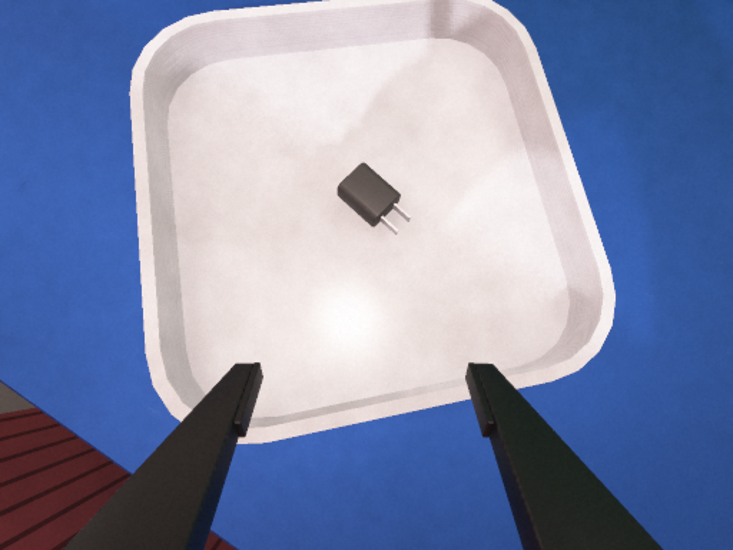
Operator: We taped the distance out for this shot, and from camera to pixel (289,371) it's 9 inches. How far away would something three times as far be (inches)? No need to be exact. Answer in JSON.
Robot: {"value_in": 27}
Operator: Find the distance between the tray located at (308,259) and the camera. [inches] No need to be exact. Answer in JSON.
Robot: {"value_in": 10}
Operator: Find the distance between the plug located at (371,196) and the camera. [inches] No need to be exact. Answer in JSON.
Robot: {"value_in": 9}
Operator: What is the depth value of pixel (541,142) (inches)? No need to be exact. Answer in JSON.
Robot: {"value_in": 10}
